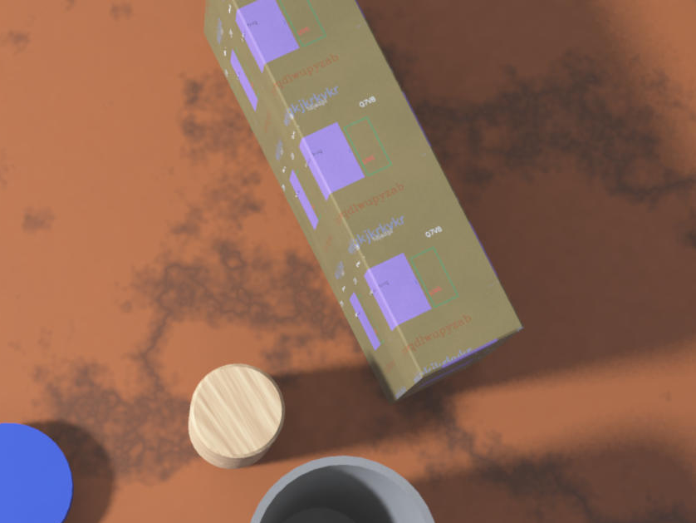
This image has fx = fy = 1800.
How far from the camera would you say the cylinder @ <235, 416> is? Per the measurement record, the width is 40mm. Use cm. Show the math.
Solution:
True size ~ 4.0 cm (as stated)
Edge pixels: (195, 389), (272, 441)
Size in pixels = sqrt((272 - 195)**2 + (441 - 389)**2) = 93 px
Distance from the camera = focal length * true size / size in pixels = 1800 * 4.0 / 93 = 77.4 cm
